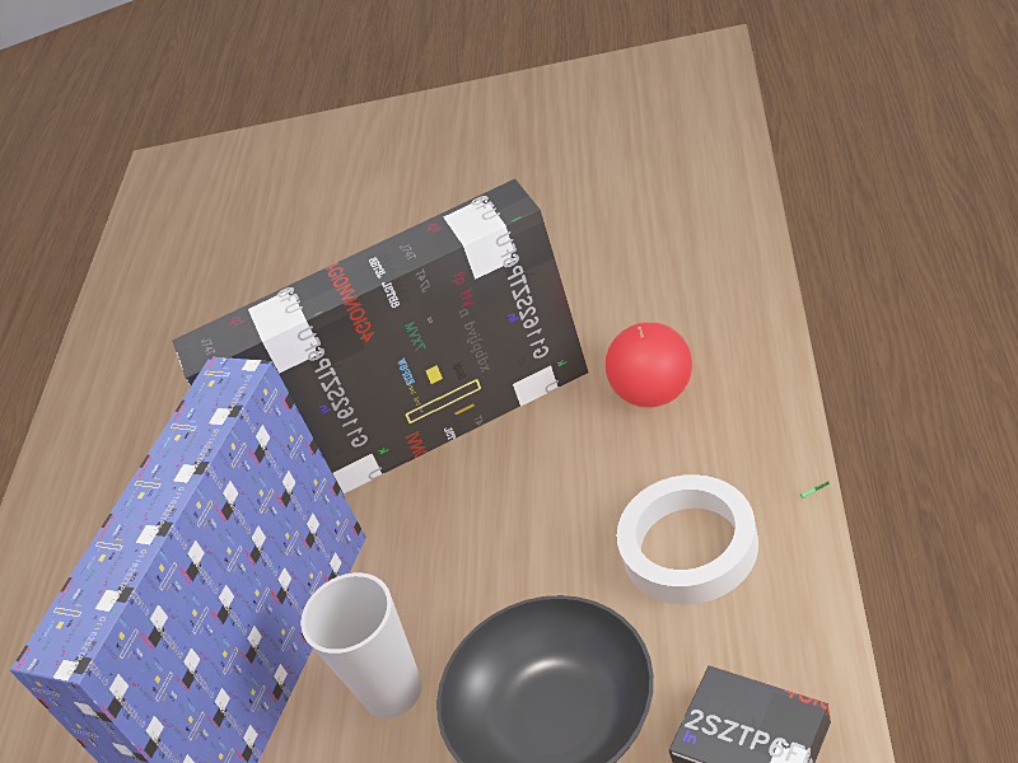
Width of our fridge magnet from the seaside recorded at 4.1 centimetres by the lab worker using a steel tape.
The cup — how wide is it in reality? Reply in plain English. My estimate is 5.7 centimetres.
